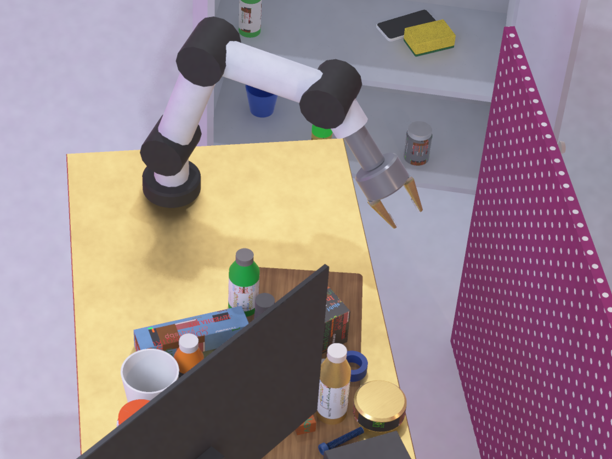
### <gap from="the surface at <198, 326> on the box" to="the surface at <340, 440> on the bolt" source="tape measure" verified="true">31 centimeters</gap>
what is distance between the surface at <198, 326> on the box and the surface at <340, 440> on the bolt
You said it's 31 centimeters.

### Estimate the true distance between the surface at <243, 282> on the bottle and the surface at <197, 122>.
It comes to 31 centimeters.

